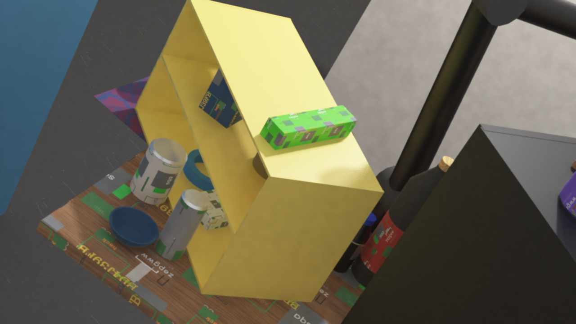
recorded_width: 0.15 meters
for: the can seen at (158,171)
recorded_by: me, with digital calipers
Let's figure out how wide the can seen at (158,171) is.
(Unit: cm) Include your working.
True size ≈ 15.0 cm (as stated)
So the width is 15.0 cm.
